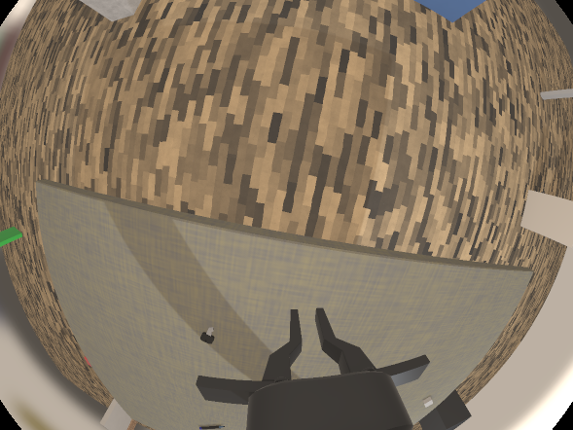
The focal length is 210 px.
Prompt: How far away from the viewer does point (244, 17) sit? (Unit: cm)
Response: 72.3 centimeters

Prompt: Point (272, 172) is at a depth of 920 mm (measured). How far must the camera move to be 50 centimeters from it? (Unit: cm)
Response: 42 centimeters

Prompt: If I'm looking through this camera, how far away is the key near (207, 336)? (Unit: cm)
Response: 26.6 centimeters

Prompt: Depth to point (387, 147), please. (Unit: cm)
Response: 89.2 centimeters

